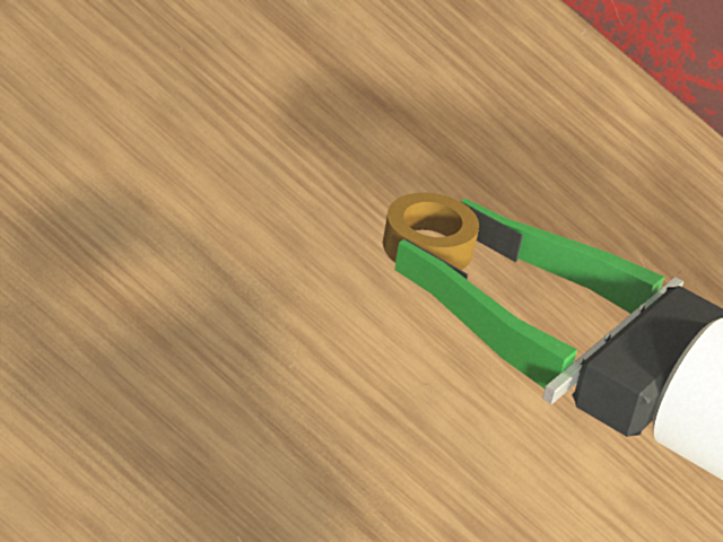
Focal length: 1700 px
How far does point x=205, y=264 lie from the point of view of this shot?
1.081 m
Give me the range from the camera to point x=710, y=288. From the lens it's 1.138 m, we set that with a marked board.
1.138 m
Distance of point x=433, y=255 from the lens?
0.889 m
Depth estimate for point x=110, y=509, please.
1.037 m
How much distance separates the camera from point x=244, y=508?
1.051 m
